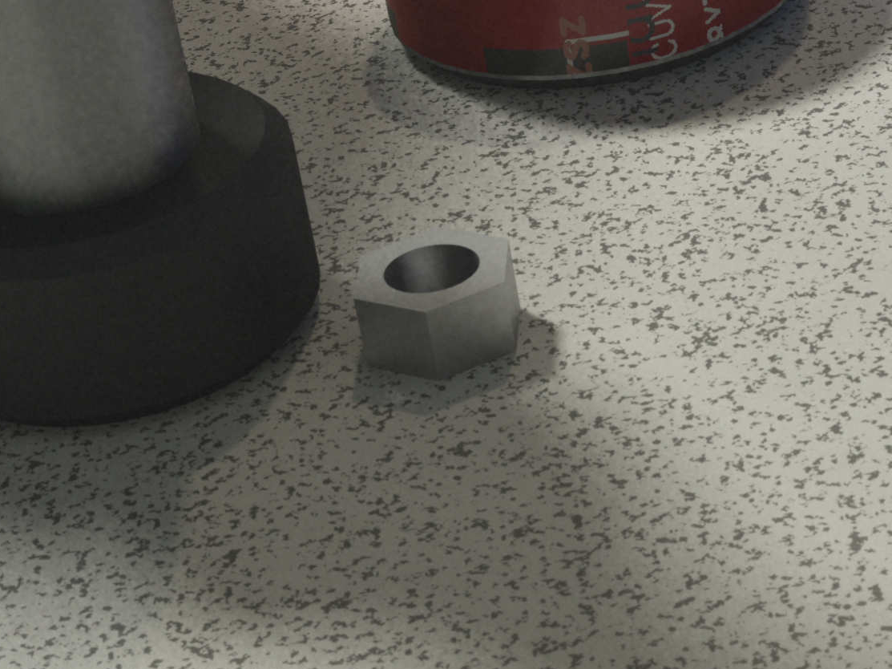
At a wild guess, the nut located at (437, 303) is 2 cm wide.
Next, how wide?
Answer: 2.7 cm.
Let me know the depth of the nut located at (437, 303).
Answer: 55.5 cm.
